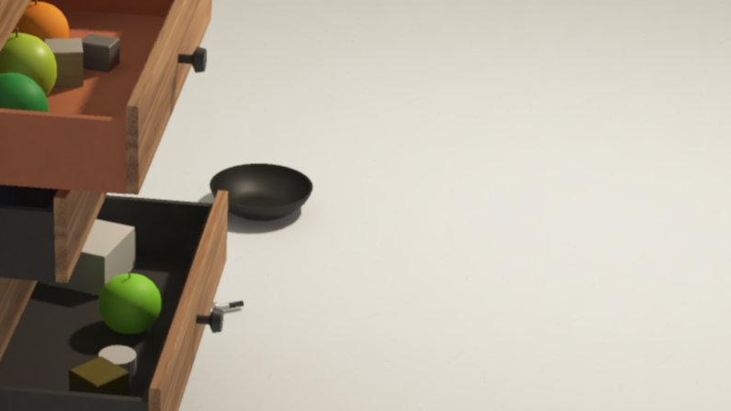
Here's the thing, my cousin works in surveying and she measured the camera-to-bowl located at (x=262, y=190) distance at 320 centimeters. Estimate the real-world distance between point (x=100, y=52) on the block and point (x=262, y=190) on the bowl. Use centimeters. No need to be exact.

It comes to 73 centimeters.

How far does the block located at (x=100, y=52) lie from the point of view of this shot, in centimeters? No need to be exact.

249 centimeters.

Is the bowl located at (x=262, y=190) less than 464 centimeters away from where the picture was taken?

yep

